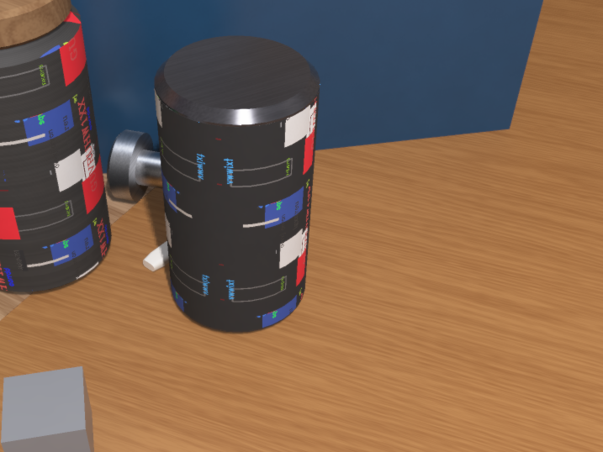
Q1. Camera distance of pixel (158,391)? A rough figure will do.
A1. 0.34 metres

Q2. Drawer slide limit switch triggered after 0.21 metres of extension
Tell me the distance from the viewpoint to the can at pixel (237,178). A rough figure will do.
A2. 0.31 metres

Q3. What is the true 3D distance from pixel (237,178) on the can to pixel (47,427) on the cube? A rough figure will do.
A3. 0.12 metres

